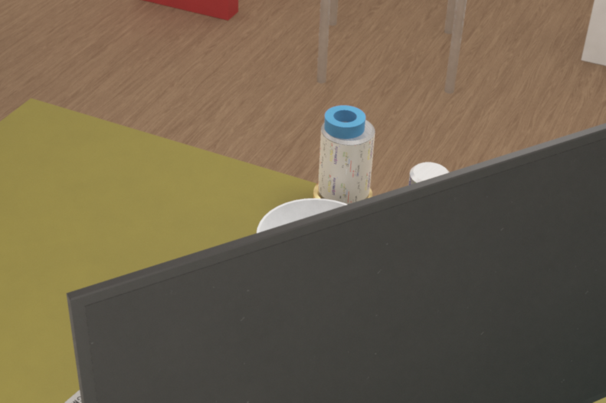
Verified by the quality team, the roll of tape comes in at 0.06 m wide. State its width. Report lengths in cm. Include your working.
Physical size = 6.0 cm (given)
There's nothing to calculate: the width is 6.0 cm.
